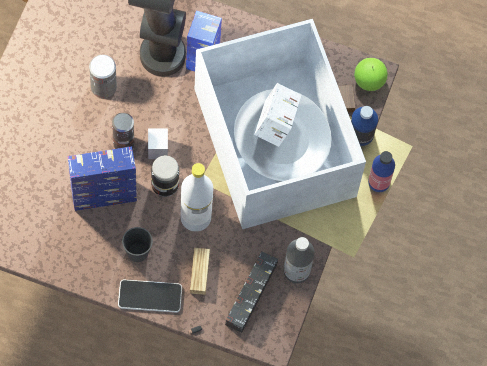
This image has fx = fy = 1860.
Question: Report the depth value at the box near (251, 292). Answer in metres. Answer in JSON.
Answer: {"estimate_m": 4.49}

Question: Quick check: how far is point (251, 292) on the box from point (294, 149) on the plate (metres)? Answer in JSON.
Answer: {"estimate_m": 0.37}

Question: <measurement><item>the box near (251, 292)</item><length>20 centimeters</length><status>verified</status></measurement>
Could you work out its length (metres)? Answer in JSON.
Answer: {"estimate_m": 0.2}

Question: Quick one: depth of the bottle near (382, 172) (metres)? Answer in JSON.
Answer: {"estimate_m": 4.47}

